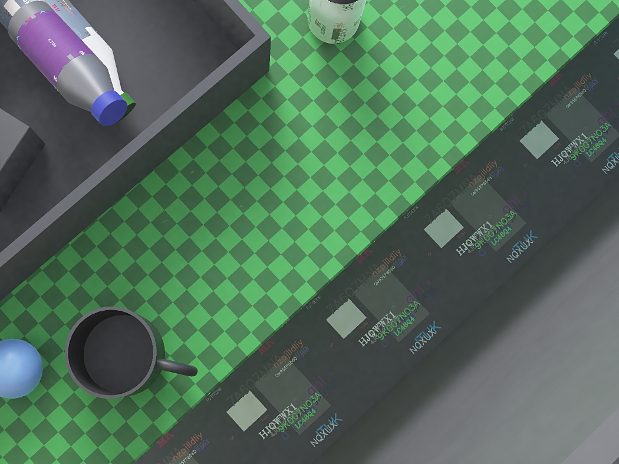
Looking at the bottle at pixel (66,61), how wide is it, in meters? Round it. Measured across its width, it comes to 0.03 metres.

0.03 metres

